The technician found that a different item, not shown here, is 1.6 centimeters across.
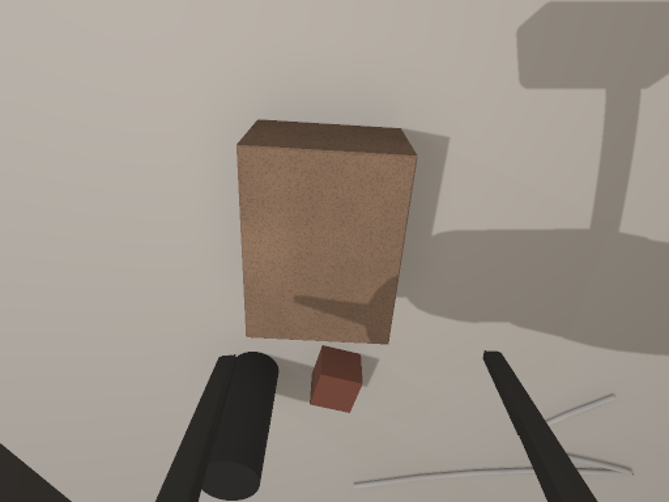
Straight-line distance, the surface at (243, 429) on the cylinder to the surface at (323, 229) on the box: 13.2 centimeters.
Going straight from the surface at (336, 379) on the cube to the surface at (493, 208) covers 14.4 centimeters.
